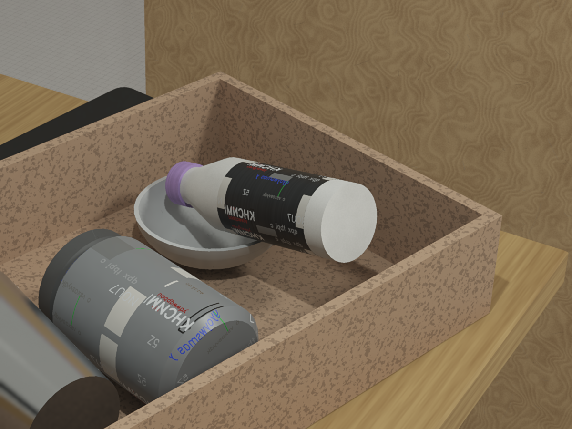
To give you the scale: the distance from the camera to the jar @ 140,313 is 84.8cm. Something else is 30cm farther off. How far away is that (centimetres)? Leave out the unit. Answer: 114.8
